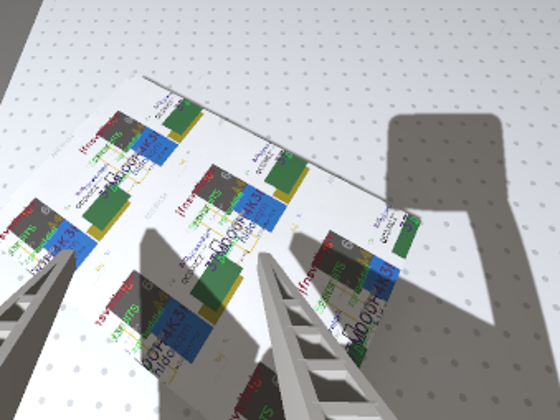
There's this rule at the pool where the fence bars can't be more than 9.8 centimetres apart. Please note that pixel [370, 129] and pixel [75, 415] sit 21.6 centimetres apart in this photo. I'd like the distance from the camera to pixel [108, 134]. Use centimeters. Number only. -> 21
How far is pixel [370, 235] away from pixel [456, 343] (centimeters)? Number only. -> 5.8
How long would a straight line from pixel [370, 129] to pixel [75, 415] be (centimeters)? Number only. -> 21.6
